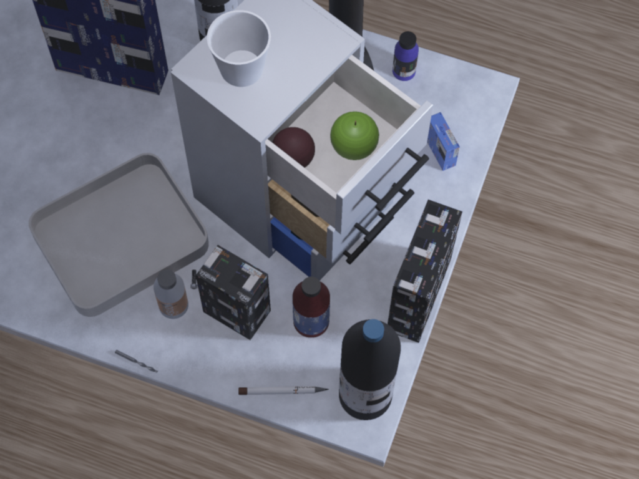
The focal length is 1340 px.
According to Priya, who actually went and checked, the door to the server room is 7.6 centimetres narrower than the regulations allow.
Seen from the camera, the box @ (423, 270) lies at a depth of 207 centimetres.
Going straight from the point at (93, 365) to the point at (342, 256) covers 81 centimetres.
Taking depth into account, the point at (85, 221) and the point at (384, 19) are 117 centimetres apart.
